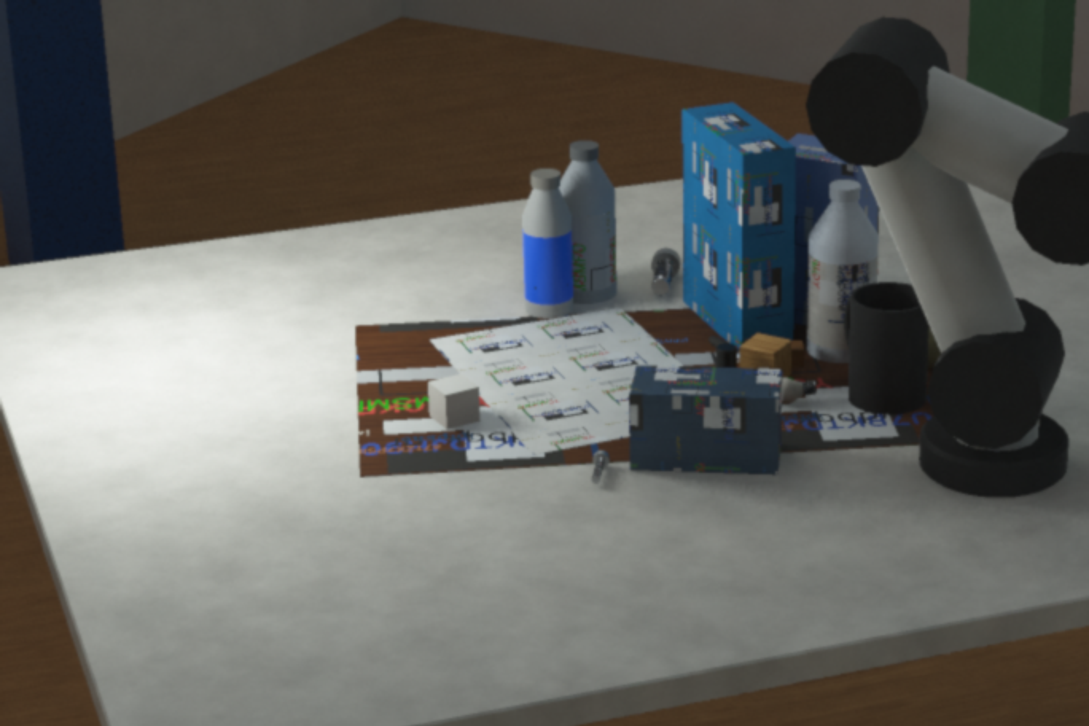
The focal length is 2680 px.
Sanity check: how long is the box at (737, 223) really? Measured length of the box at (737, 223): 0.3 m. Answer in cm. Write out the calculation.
Physical size ≈ 30.0 cm (from the question)
There's nothing to calculate: the length is 30.0 cm.
